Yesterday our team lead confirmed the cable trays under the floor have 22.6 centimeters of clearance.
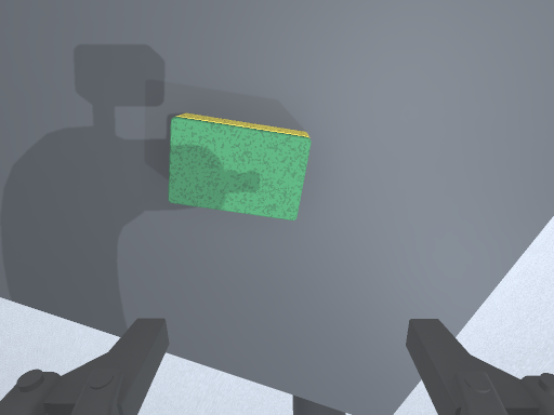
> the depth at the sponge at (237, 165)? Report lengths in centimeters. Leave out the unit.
25.9
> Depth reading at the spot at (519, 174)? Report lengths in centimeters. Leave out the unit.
29.3
